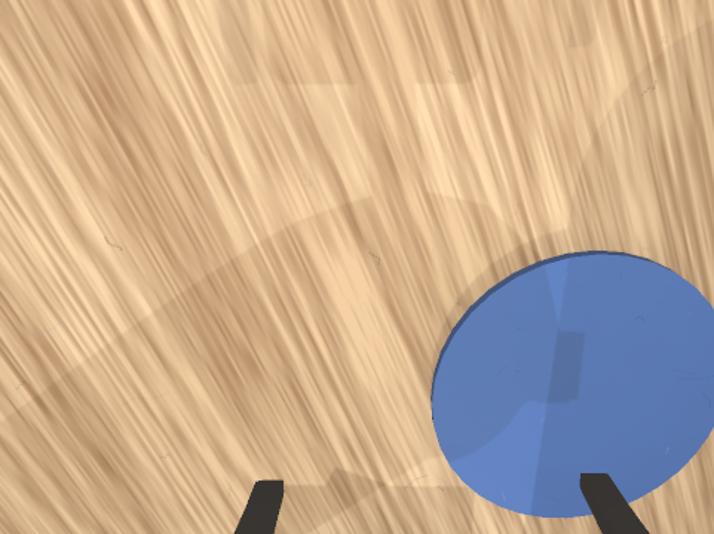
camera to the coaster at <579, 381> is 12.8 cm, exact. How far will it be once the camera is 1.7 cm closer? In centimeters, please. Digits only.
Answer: 11.1
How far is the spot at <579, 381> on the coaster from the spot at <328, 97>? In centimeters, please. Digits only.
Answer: 8.3
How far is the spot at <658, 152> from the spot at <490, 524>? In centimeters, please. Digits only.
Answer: 9.9
